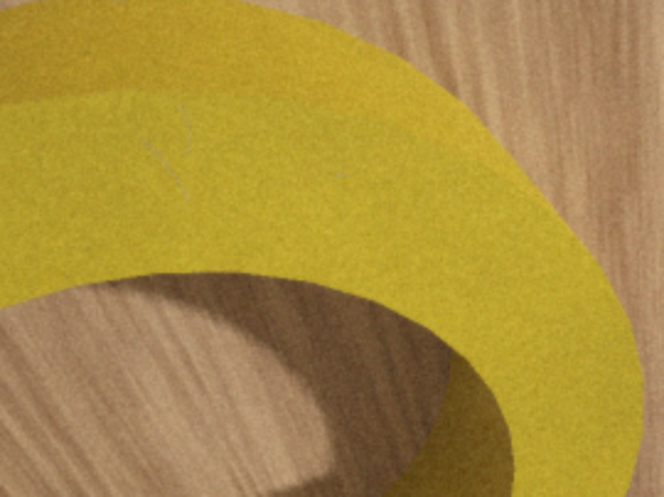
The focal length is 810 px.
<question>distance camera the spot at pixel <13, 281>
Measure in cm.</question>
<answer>6.6</answer>
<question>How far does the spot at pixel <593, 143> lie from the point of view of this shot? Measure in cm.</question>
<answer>9.9</answer>
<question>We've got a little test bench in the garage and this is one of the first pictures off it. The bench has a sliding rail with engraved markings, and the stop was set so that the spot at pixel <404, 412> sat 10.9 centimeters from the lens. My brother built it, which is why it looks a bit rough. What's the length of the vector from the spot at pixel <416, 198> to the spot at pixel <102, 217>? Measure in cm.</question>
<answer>2.4</answer>
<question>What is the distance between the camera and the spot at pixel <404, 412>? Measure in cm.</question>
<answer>10.9</answer>
